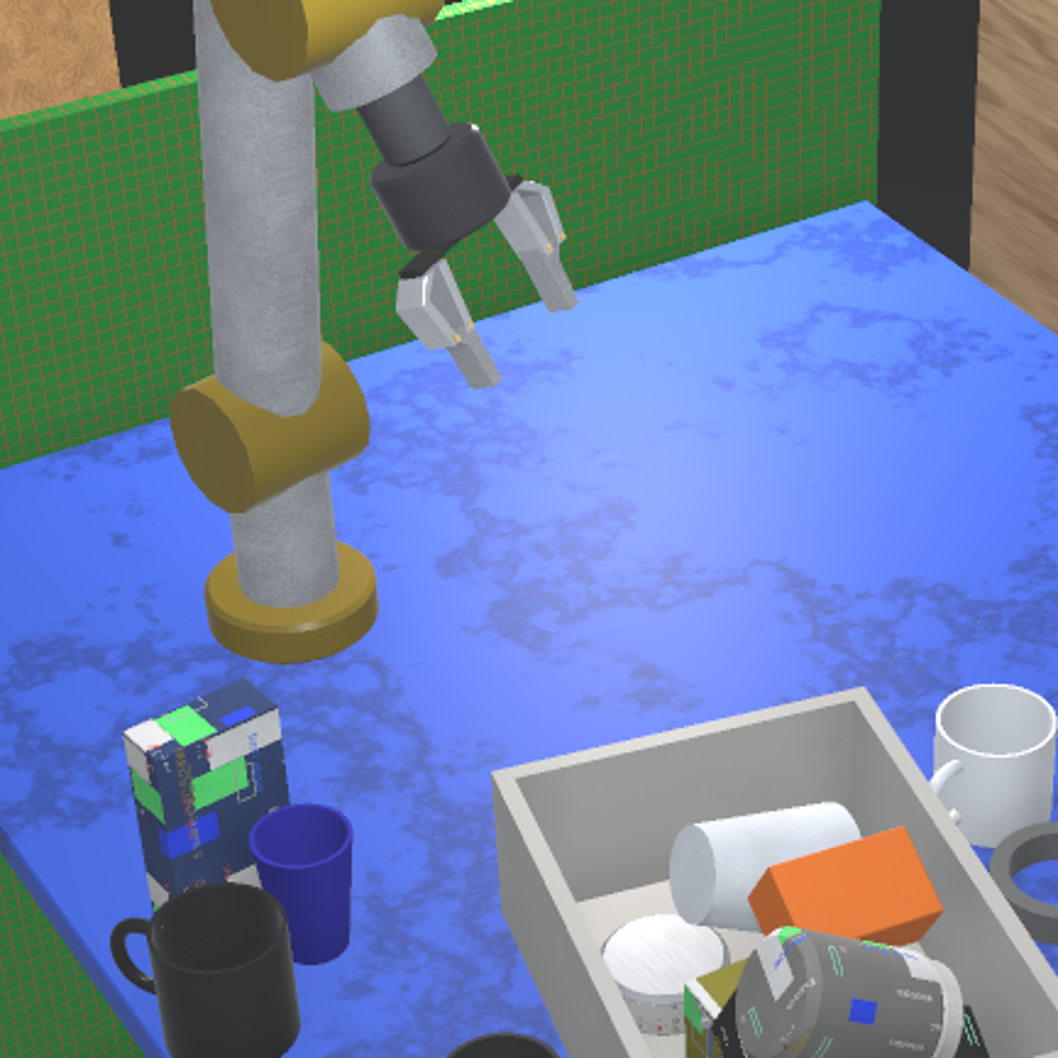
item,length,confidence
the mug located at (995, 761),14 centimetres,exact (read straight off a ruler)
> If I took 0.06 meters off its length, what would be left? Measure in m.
Going by the figure you gave, it's 0.08 meters.
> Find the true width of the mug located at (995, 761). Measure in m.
0.1 meters wide.
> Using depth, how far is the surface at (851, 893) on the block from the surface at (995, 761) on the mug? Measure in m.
It comes to 0.28 meters.
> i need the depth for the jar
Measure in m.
Depth: 2.1 meters.
